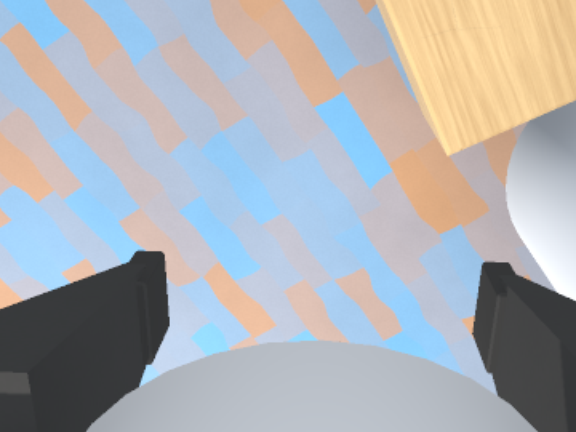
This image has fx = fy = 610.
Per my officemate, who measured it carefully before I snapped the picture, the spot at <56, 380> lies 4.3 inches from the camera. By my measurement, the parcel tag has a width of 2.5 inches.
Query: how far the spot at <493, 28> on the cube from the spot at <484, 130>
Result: 1.3 inches.
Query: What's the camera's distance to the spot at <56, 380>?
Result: 4.3 inches.
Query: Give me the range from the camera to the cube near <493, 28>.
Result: 7.5 inches.
